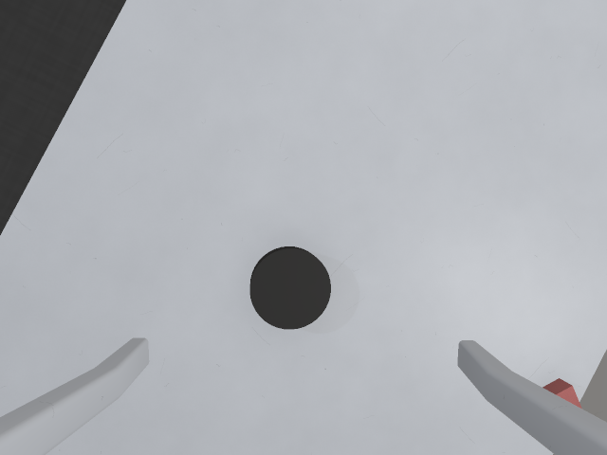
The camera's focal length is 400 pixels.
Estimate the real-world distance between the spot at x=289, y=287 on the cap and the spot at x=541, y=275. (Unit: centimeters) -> Estimated: 19.5 cm.
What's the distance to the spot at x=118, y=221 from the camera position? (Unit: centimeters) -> Its depth is about 27 cm.
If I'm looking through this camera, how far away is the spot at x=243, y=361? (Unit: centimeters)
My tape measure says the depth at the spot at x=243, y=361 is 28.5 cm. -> According to the information above, 28.5 cm.
